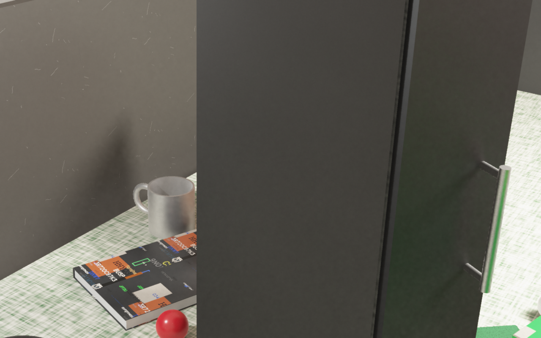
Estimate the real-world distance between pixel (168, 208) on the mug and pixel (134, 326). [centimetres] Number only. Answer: 24.5
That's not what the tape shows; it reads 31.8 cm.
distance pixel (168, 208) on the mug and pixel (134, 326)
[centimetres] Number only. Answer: 31.8
